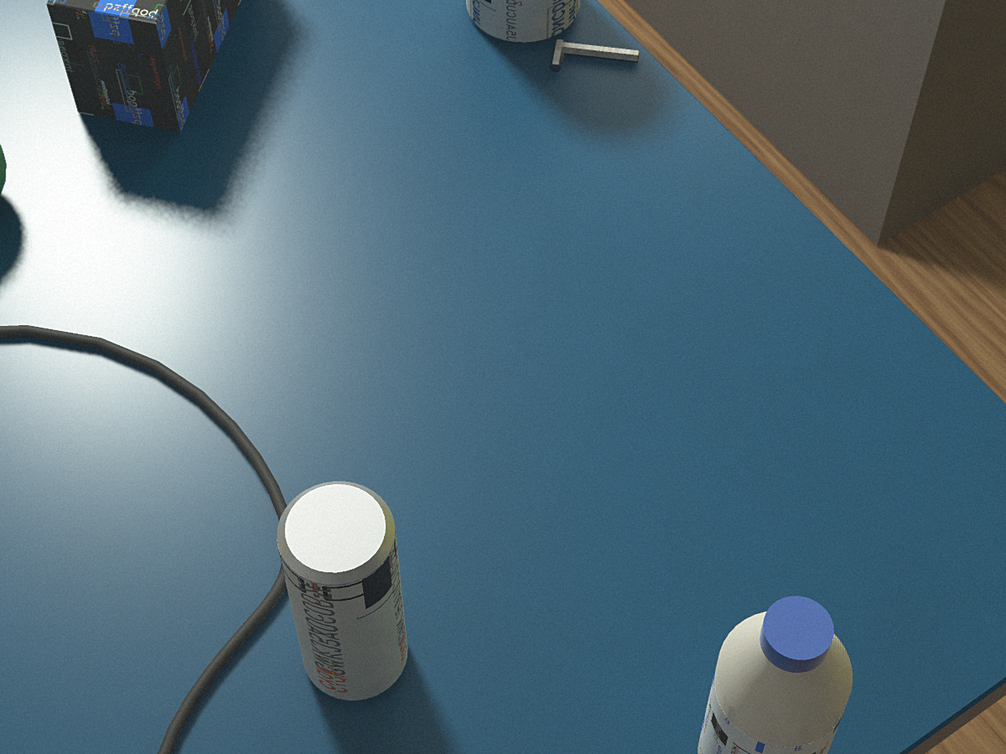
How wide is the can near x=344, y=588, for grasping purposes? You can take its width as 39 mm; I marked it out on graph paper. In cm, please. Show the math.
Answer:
Real size = 3.9 cm, as given
There's nothing to calculate: the width is 3.9 cm.
